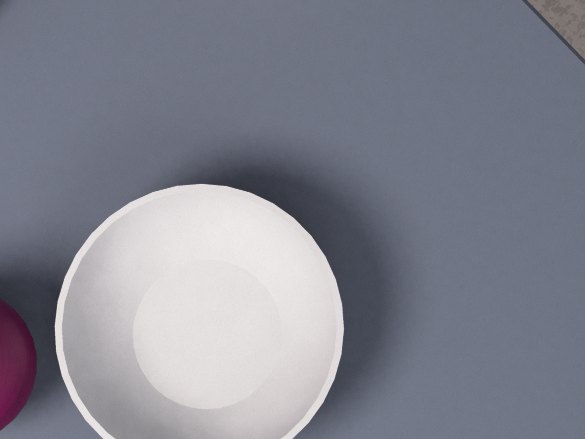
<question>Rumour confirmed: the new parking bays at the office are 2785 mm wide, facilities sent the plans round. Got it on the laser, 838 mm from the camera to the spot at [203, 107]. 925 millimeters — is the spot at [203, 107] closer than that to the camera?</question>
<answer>Yes.</answer>
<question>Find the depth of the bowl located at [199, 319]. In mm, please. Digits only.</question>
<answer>824</answer>
